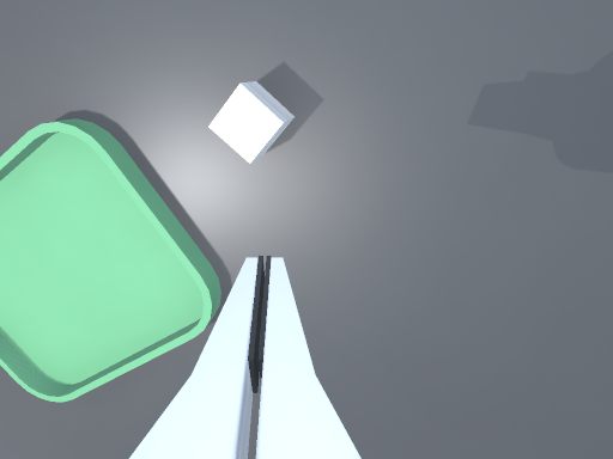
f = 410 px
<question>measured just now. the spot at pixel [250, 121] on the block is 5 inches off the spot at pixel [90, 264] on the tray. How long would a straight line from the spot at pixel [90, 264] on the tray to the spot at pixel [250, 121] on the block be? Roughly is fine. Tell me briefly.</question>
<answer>Straight line: 5 inches.</answer>
